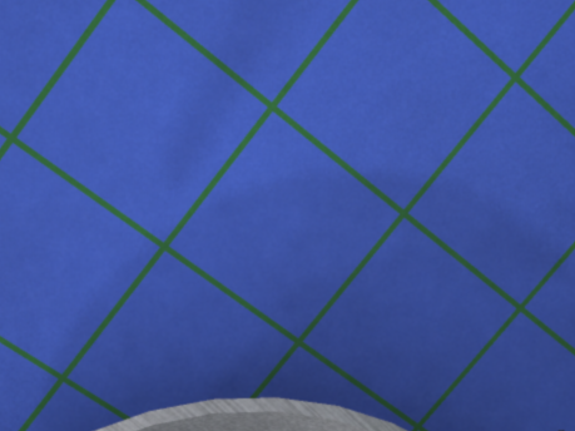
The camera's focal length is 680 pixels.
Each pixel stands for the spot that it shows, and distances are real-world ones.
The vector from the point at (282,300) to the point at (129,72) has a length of 0.06 meters.
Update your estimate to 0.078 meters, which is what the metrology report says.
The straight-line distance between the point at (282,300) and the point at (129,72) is 0.078 meters.
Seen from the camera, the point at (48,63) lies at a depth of 0.18 meters.
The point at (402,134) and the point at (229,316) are 0.073 meters apart.
